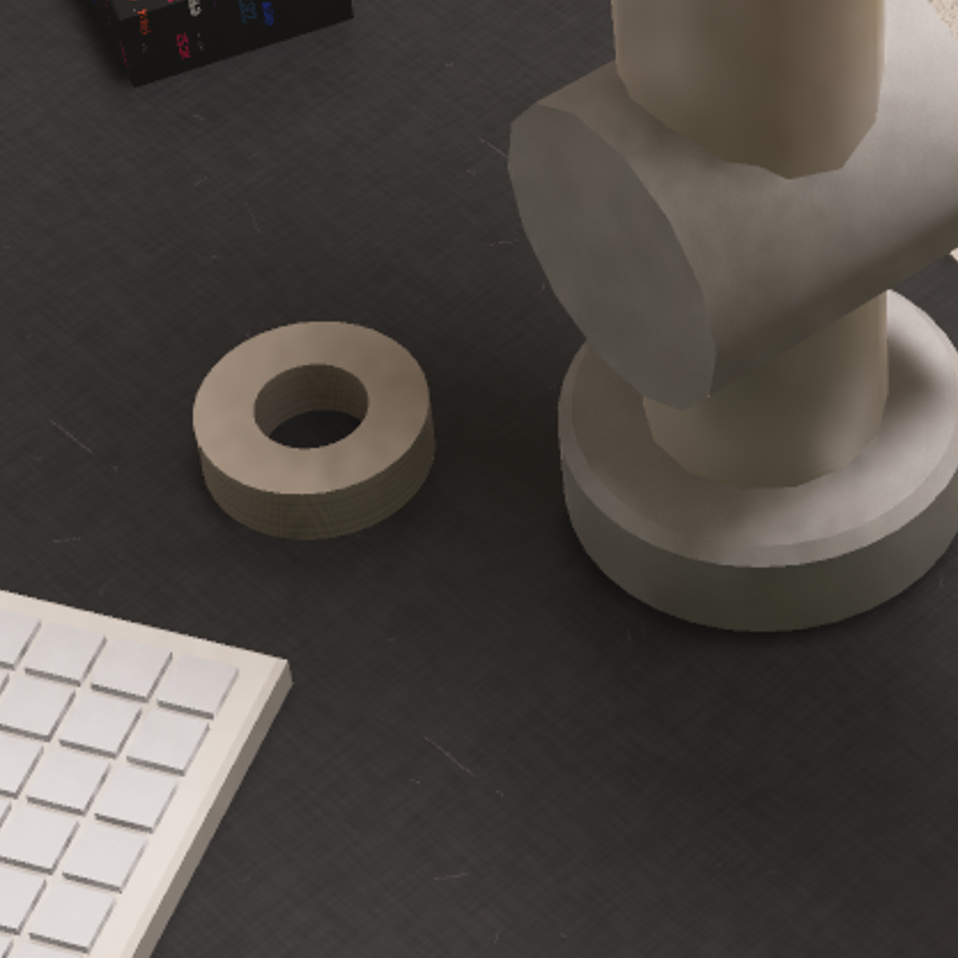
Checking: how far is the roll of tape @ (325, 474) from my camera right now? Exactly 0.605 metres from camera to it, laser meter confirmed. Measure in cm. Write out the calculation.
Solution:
Distance from the camera ~ 60.5 cm (your figure)
So the depth is 60.5 cm.
